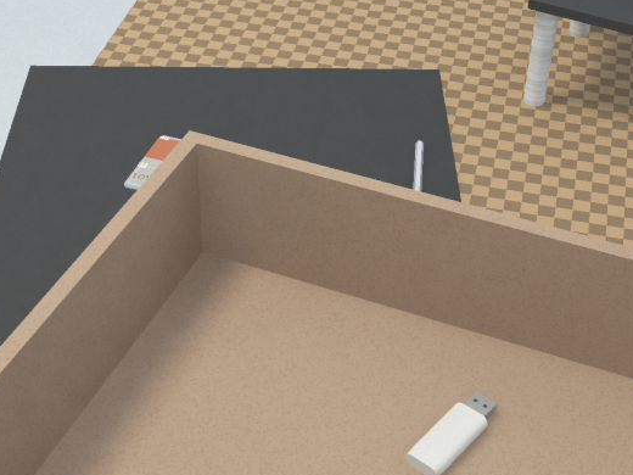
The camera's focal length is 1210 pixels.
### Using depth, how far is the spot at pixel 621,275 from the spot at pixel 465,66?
Around 11.5 in

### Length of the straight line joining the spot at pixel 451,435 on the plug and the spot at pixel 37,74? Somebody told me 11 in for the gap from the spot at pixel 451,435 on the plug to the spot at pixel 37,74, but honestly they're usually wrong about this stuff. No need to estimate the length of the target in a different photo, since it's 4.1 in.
Around 15.5 in

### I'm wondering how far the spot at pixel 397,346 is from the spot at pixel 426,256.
Around 1.9 in

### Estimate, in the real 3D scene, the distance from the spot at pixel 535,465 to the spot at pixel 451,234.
Around 4.5 in

